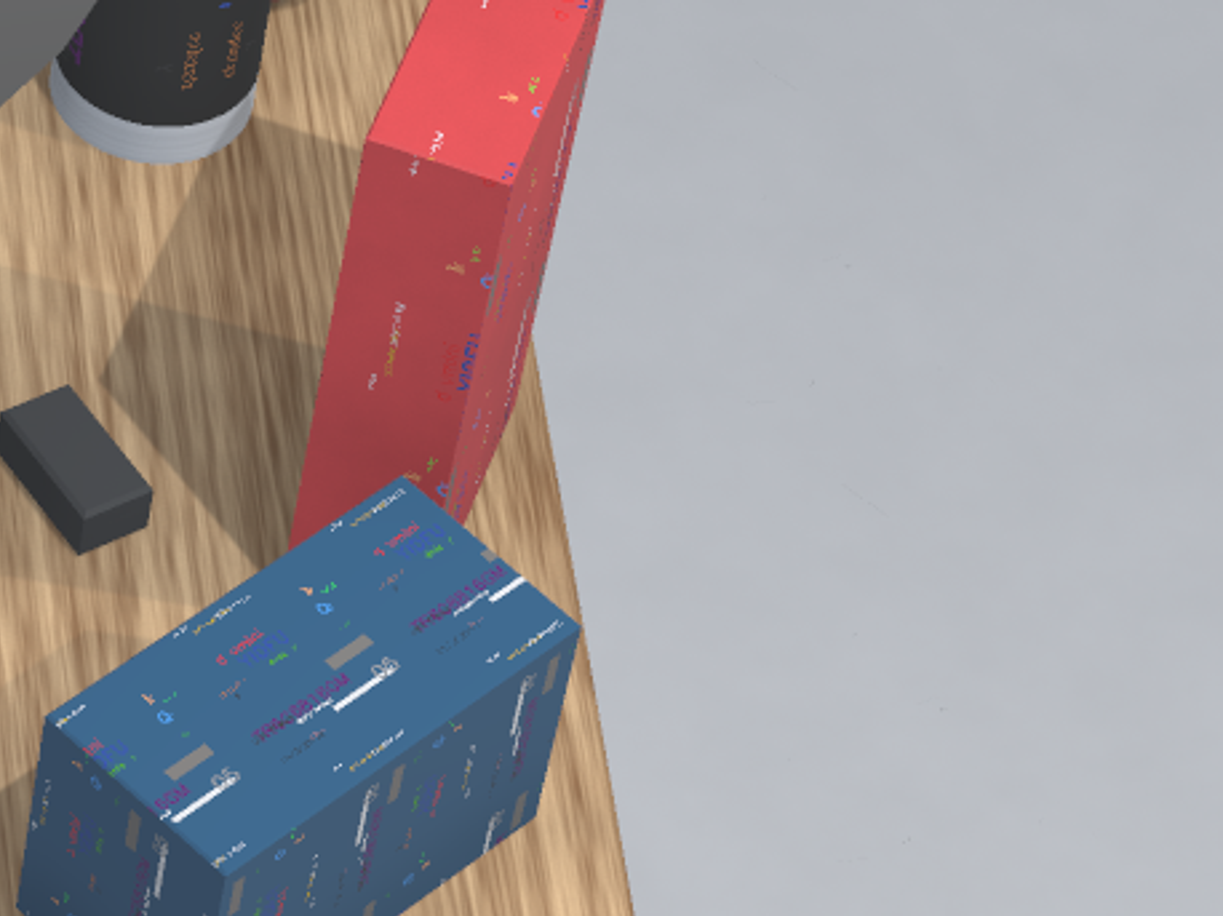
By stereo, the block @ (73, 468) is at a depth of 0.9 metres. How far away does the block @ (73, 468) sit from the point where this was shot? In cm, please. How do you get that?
Depth = 90.0 cm (given)
There's nothing to calculate: the depth is 90.0 cm.
